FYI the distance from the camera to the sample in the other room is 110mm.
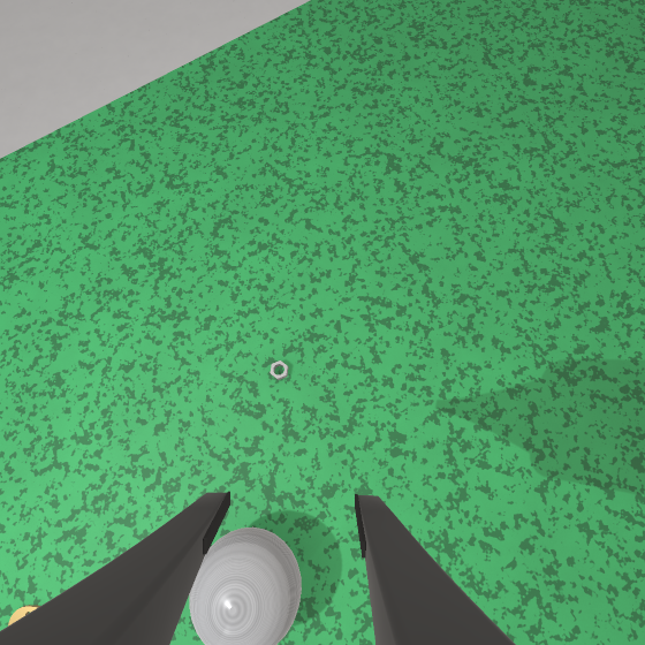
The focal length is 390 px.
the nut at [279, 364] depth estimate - 310mm.
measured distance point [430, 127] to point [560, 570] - 381mm.
